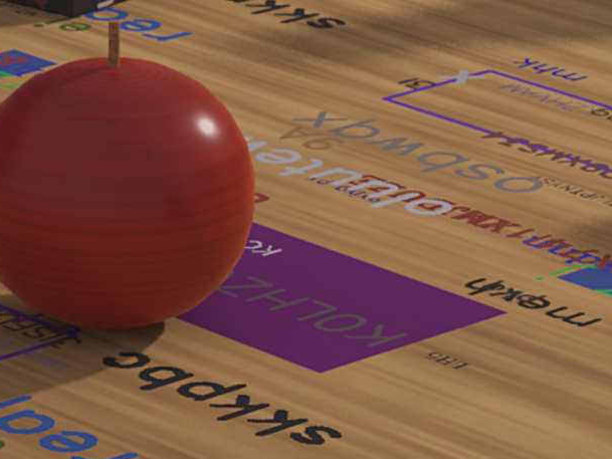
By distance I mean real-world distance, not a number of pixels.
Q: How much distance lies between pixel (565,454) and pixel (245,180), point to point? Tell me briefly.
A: ~0.101m
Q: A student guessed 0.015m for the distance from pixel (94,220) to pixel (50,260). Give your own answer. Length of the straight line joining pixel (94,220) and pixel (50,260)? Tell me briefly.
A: About 0.014m.
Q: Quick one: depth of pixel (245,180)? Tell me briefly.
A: Looks like 0.952m.
